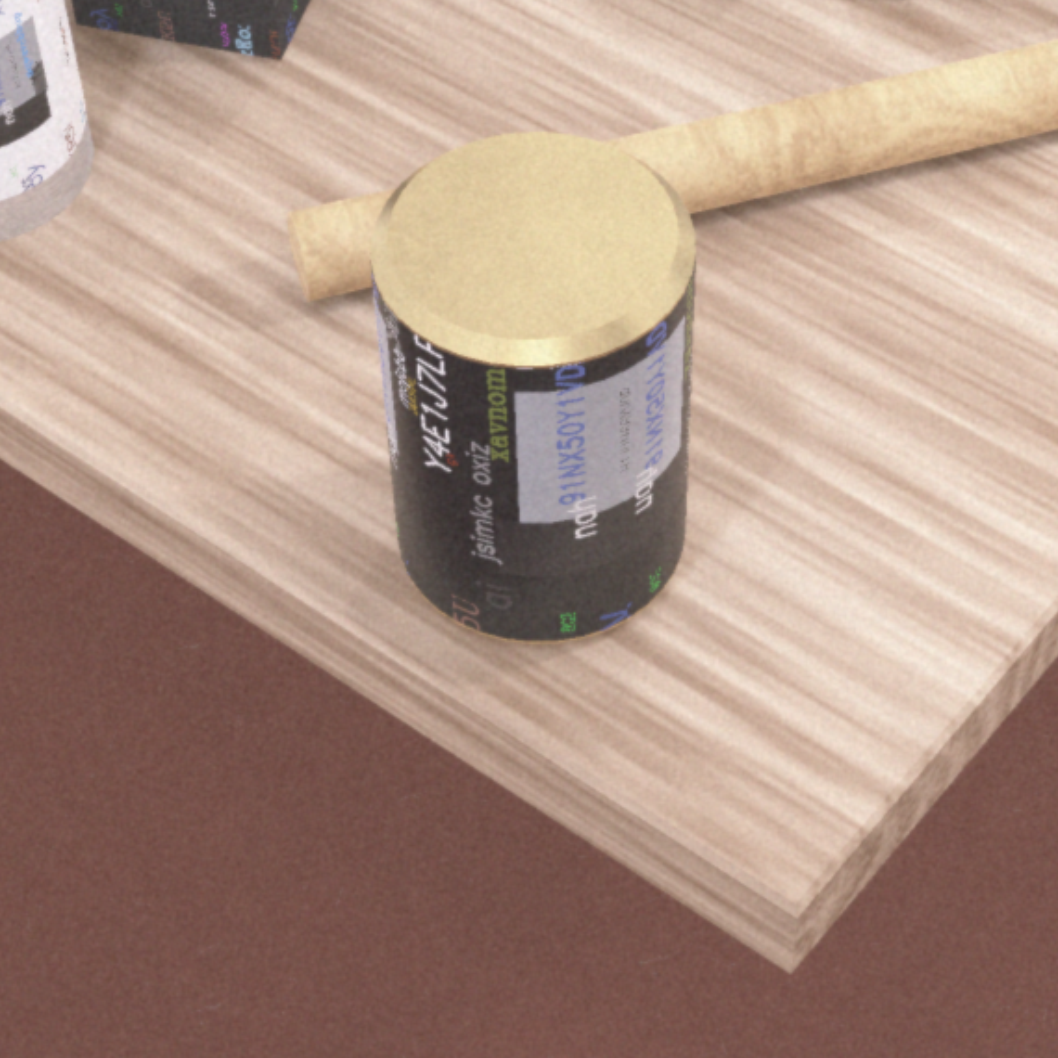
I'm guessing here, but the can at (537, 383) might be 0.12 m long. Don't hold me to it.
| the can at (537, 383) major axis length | 0.13 m |
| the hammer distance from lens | 0.76 m |
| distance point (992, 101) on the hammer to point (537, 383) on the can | 0.23 m |
